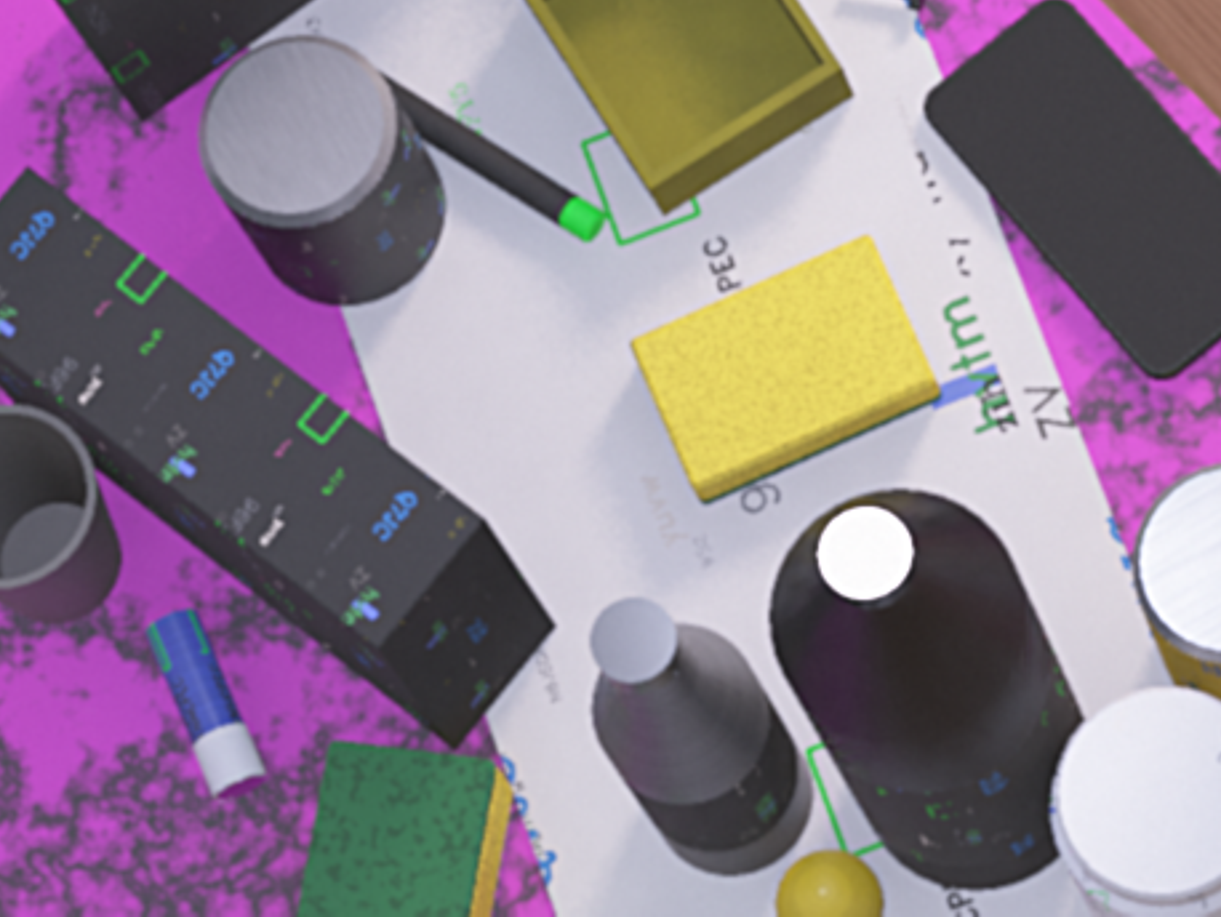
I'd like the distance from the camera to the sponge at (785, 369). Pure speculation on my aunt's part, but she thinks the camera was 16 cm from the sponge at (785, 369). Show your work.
True size ≈ 6.9 cm
Endpoints: (747, 286), (822, 451)
Size in the image = √((822 - 747)² + (451 - 286)²) = 181 px
Focal length ≈ 8330 px
Depth = focal length × true size / size in the image = 8330 × 6.9 / 181 = 317.6 cm
